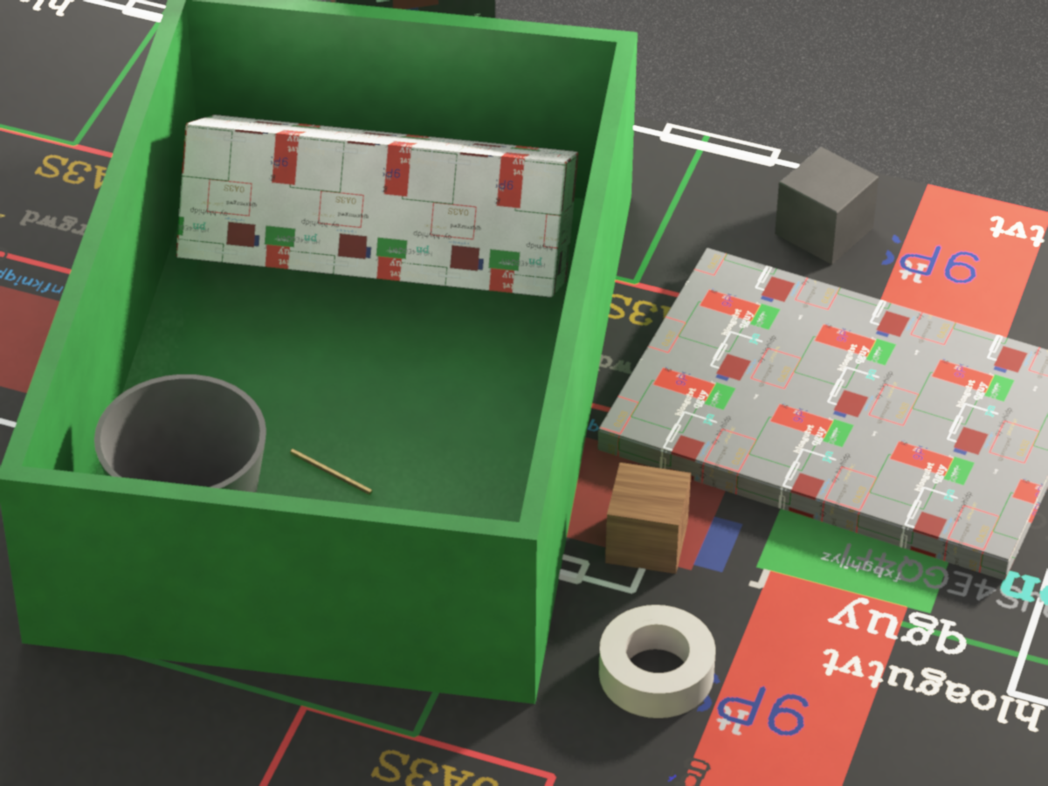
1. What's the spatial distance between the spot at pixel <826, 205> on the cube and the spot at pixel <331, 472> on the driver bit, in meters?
Approximately 0.32 metres
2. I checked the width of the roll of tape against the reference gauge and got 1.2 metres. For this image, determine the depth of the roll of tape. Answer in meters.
Approximately 1.63 metres
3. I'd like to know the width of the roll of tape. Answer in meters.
About 0.06 metres, going by the photo. Is 1.2 metres a typo?
